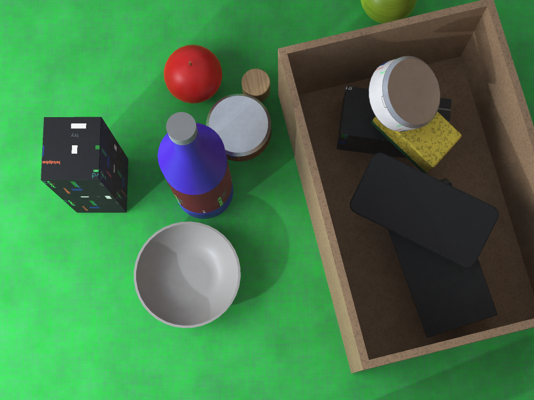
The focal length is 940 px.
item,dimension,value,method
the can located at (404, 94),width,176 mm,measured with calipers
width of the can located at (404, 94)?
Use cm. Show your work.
True span = 17.6 cm (from the question)
No estimate is needed, so the answer is 17.6 cm.
